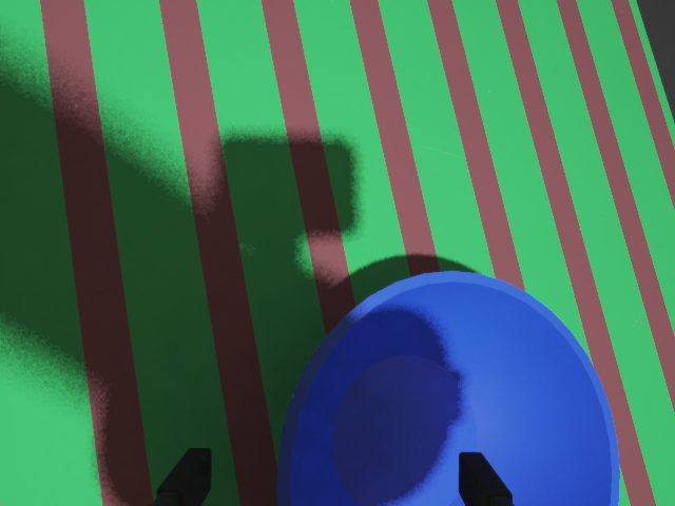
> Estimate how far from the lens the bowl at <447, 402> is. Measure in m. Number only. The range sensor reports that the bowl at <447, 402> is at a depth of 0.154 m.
0.154
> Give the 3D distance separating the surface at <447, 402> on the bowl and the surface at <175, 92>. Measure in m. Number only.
0.137
